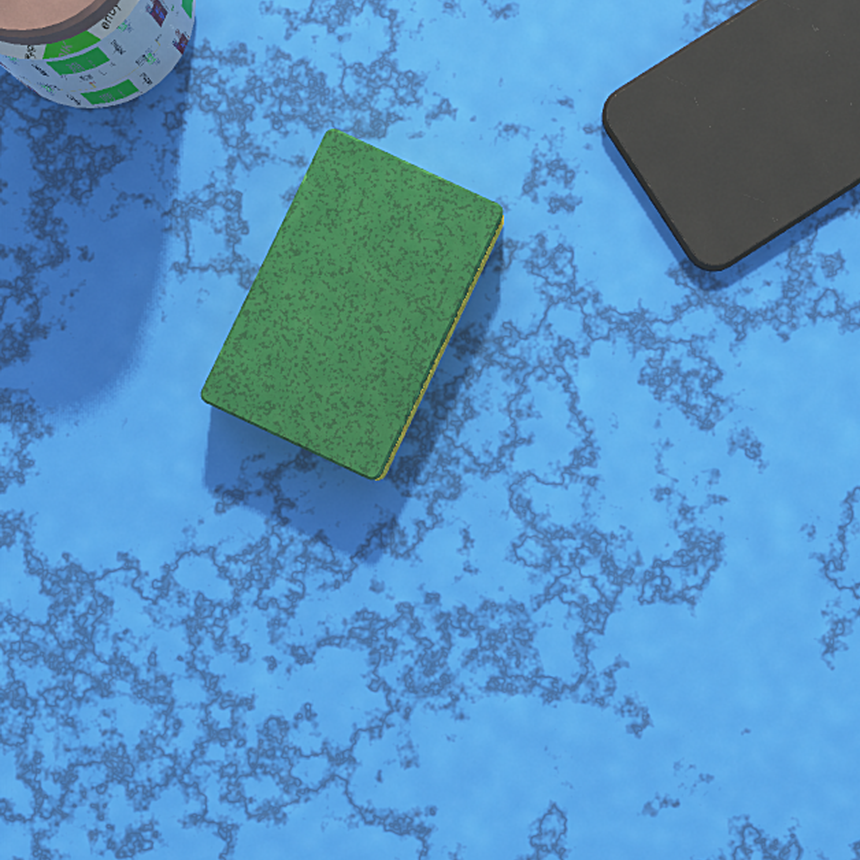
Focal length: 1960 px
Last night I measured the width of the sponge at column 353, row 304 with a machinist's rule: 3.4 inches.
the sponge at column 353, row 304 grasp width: 3.4 inches
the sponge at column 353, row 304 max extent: 5.1 inches
